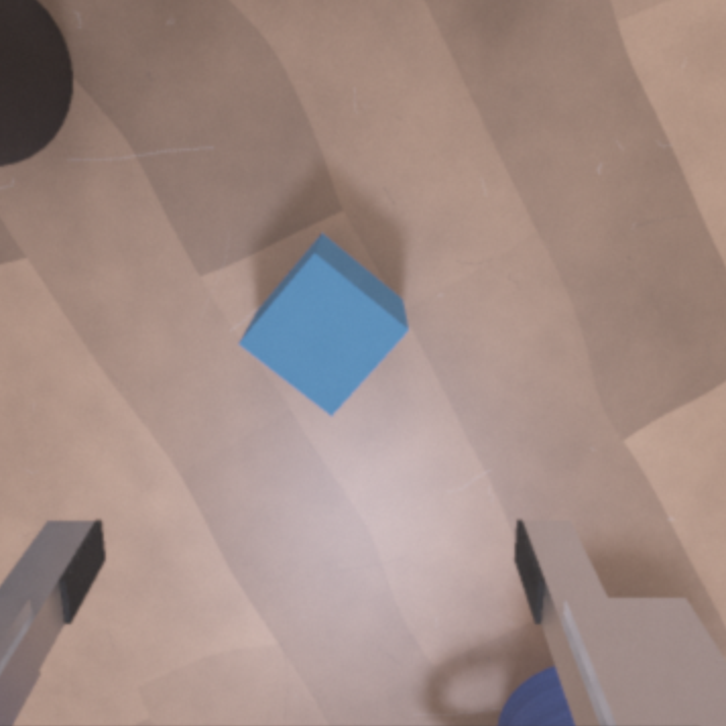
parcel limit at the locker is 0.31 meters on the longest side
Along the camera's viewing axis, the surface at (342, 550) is 0.315 meters out.
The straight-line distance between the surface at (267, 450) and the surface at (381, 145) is 0.129 meters.
